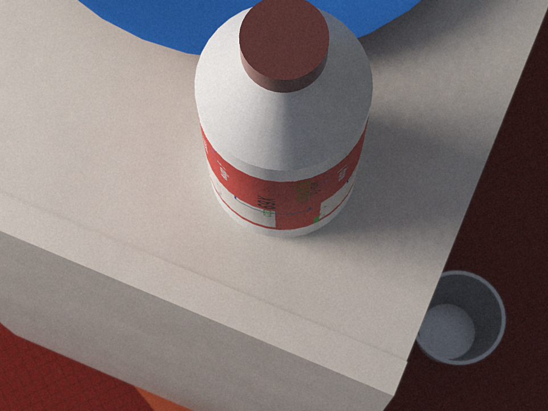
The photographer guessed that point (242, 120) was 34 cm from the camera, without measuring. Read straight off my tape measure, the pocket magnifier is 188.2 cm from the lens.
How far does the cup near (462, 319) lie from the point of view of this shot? About 117 cm.
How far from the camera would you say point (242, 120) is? Approximately 47.6 cm.
